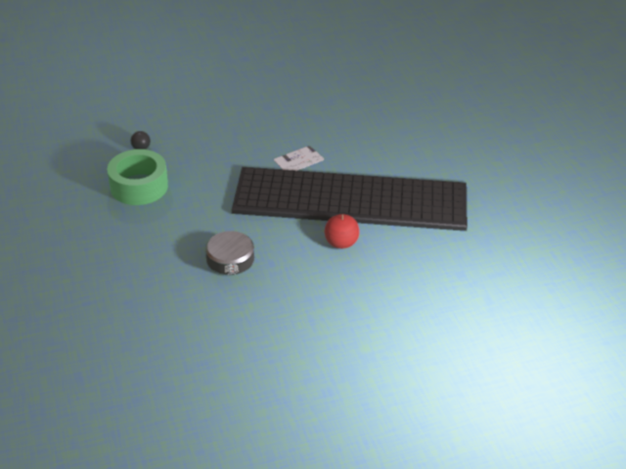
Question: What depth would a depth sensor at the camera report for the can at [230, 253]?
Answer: 181 cm

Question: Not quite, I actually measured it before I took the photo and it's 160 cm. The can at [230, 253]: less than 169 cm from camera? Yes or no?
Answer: yes

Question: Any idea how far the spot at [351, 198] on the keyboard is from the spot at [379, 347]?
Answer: 32 cm

